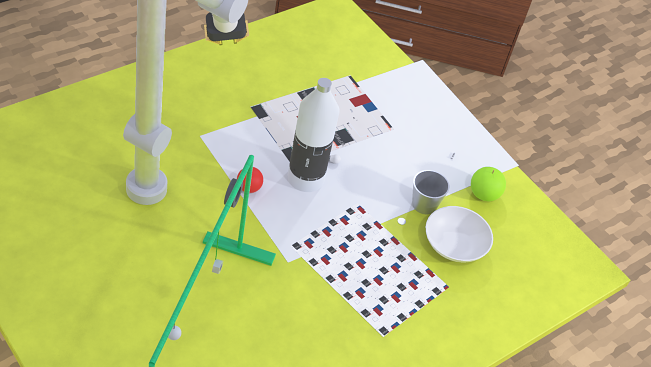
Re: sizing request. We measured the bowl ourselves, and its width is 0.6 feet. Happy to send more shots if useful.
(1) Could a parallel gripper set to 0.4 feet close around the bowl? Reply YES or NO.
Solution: NO
